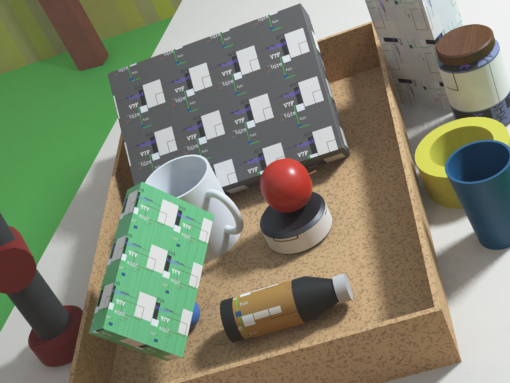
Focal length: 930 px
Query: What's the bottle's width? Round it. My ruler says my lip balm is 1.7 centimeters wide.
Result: 5 centimeters
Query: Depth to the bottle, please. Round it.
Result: 100 centimeters
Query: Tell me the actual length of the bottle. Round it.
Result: 15 centimeters
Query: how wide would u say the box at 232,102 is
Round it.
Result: 29 centimeters
